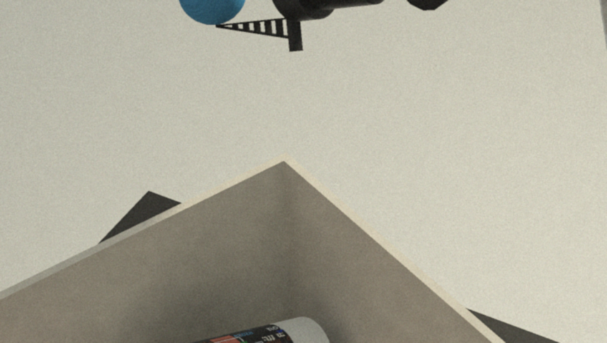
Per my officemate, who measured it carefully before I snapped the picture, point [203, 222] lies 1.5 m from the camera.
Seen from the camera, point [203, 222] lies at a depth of 1.5 m.
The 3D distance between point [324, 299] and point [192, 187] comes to 1.5 m.
